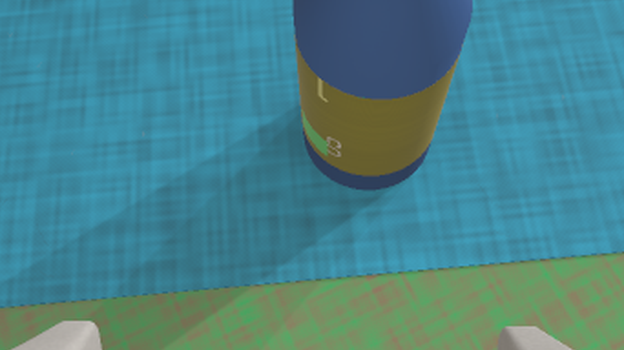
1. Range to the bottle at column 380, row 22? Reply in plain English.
Close to 0.173 m.
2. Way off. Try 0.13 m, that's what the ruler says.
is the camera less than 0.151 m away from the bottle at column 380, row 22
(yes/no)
Yes
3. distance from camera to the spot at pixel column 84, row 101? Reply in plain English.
The camera is 0.211 m from the spot at pixel column 84, row 101.
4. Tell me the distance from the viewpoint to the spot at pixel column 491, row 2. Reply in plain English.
It's 0.222 m away.
